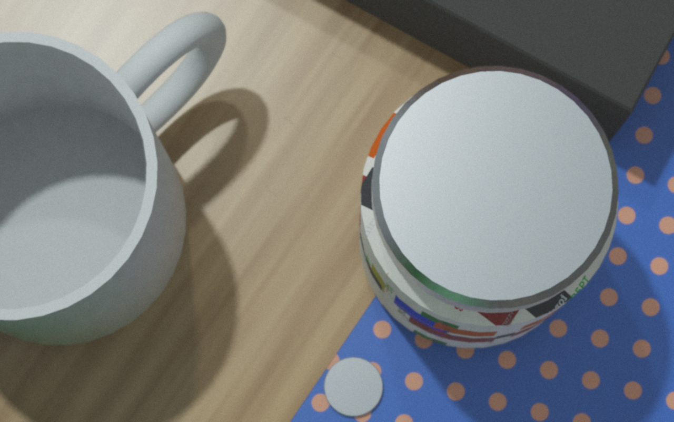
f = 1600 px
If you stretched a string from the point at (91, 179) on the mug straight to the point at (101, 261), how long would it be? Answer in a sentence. From the point at (91, 179) on the mug to the point at (101, 261) it is 2.8 centimeters.
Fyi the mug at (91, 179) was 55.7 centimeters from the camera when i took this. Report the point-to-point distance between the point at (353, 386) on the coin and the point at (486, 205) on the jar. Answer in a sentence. The 3D distance between the point at (353, 386) on the coin and the point at (486, 205) on the jar comes to 11.9 centimeters.
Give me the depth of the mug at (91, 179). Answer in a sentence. The mug at (91, 179) has a depth from the camera of 55.7 centimeters.
